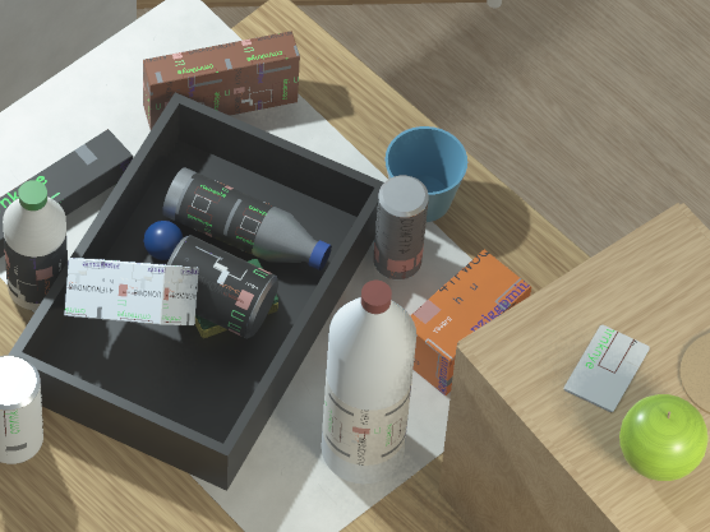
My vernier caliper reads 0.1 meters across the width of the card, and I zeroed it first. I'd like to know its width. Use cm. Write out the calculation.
Actual size = 10.0 cm (as stated)
There's nothing to calculate: the width is 10.0 cm.
